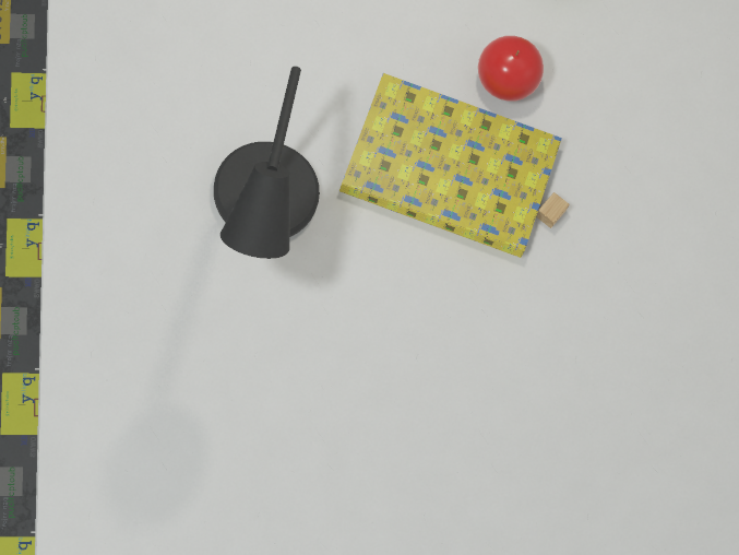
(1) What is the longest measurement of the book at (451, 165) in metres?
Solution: around 0.24m
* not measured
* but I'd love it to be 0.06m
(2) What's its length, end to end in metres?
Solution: around 0.24m
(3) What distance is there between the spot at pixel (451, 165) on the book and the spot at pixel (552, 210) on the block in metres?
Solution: around 0.14m
